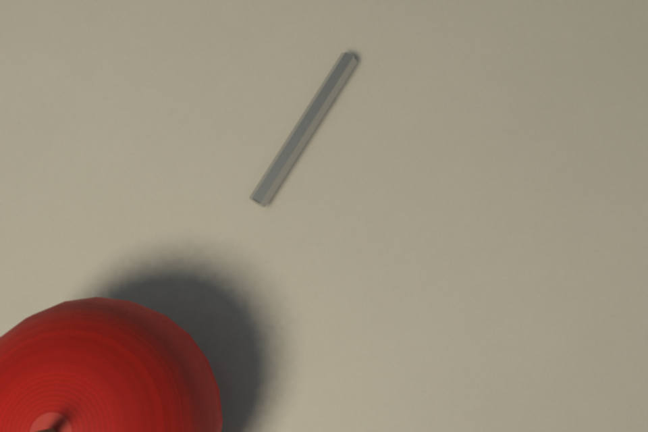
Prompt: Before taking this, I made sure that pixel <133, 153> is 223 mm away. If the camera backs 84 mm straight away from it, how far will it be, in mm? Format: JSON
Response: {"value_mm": 307}

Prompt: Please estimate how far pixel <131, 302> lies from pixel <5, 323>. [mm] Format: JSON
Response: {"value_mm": 57}

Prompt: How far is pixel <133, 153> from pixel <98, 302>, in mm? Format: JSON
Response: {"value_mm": 63}

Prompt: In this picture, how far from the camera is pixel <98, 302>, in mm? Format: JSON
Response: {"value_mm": 175}

